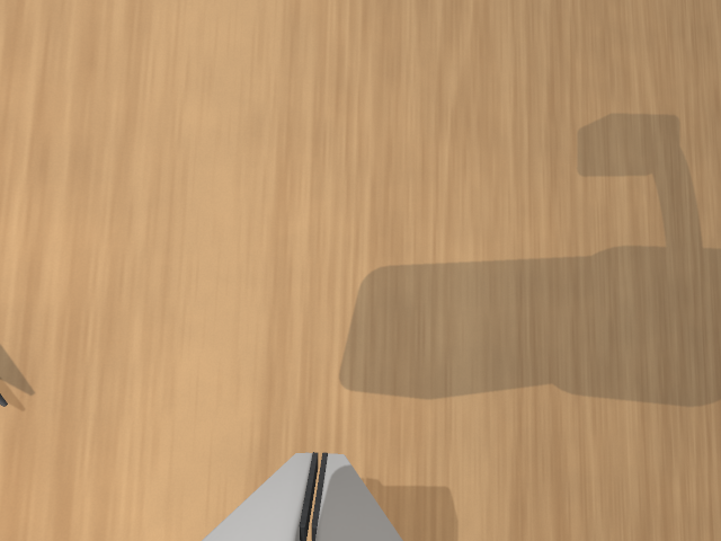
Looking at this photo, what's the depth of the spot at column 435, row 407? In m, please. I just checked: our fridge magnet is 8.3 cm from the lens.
0.2
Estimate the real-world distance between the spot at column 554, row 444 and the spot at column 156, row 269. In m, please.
0.237
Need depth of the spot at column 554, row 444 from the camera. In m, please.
0.218
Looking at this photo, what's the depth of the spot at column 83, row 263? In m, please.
0.162
